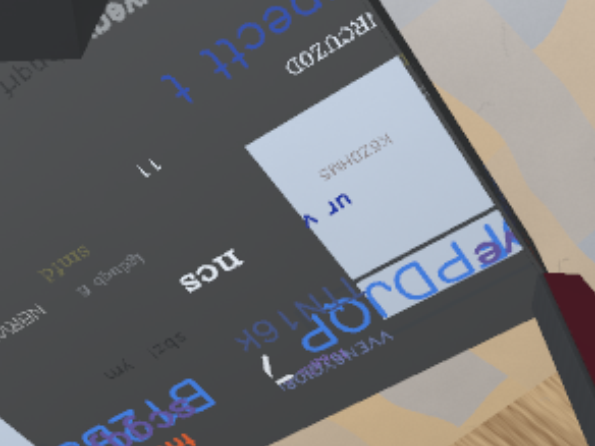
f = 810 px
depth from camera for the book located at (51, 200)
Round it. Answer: 17 cm
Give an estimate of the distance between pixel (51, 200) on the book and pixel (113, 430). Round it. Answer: 7 cm
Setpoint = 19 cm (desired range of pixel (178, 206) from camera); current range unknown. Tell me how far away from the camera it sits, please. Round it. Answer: 18 cm
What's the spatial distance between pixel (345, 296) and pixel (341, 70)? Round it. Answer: 6 cm
